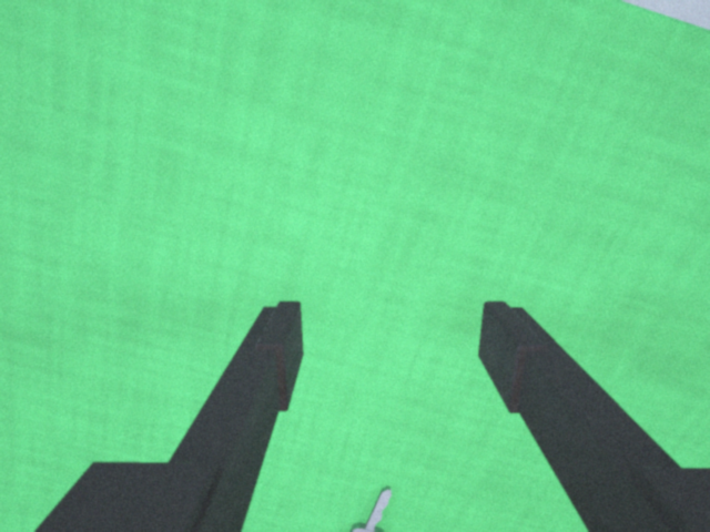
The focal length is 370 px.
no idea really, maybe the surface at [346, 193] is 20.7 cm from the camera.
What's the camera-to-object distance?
That's 15.9 cm.
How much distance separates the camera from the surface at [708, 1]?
The depth is 80.4 cm.
